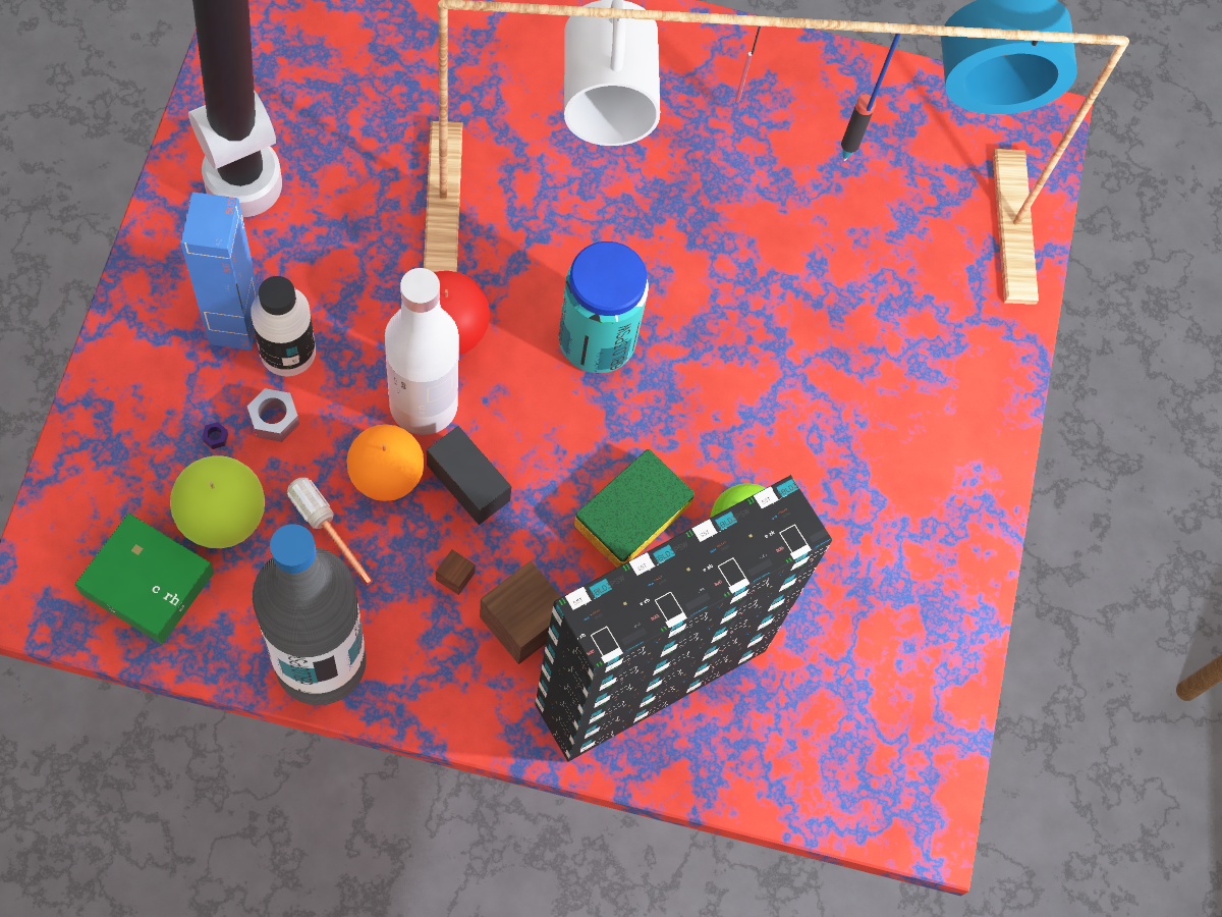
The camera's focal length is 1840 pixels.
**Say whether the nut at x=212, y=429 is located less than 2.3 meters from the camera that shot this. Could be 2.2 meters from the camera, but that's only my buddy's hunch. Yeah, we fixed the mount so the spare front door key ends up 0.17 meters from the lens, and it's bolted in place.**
Yes

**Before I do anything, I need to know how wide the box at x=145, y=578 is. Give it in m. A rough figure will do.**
0.1 meters

